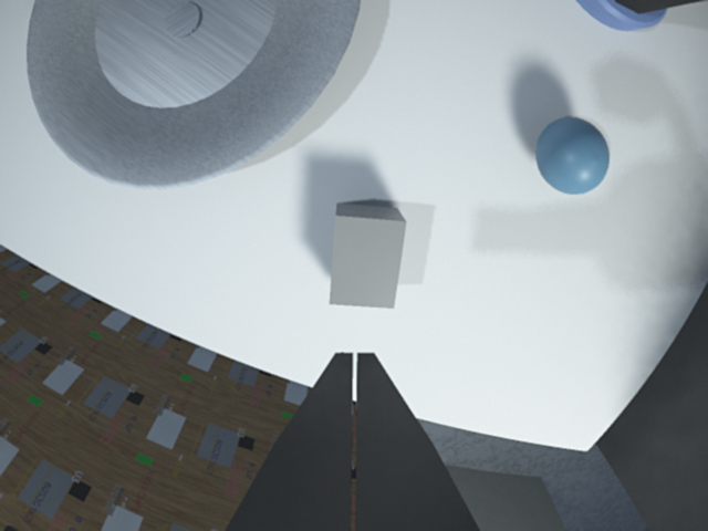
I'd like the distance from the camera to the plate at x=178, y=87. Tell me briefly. The range from the camera to the plate at x=178, y=87 is 16.8 centimeters.
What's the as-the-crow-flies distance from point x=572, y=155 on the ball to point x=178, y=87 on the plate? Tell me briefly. From point x=572, y=155 on the ball to point x=178, y=87 on the plate it is 20.6 centimeters.
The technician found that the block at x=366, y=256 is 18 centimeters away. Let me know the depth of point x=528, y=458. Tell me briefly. Along the camera's viewing axis, point x=528, y=458 is 166.1 centimeters out.
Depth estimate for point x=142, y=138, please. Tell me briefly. Point x=142, y=138 is at a depth of 17.1 centimeters.
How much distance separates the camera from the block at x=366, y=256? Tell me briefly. The z-distance from the camera to the block at x=366, y=256 is 18 centimeters.
